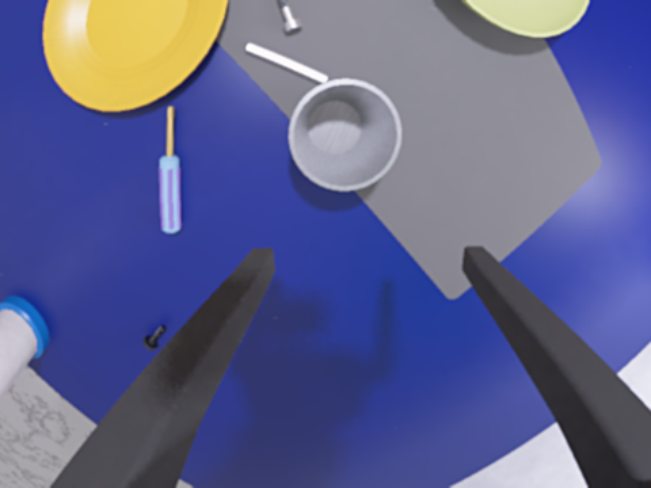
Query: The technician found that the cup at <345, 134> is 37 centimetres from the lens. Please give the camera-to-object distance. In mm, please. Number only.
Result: 370
